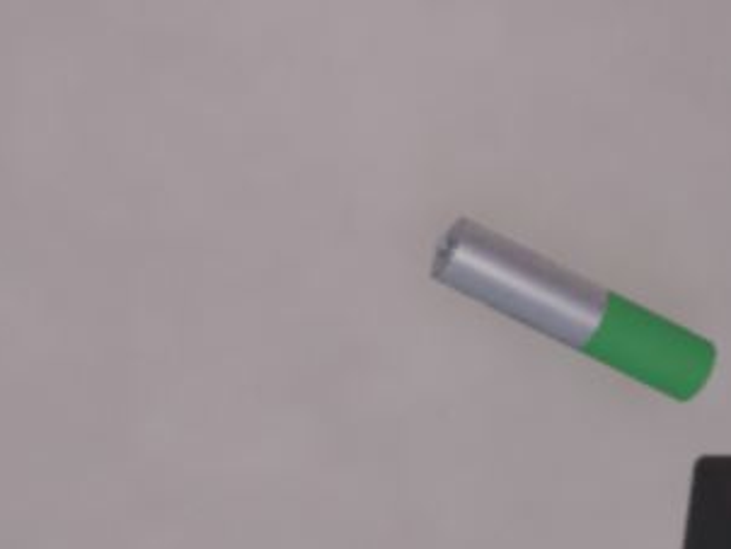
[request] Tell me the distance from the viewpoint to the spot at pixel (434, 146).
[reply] 204mm
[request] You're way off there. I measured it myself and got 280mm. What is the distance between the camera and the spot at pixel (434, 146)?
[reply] 280mm
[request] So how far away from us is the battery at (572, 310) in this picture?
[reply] 274mm
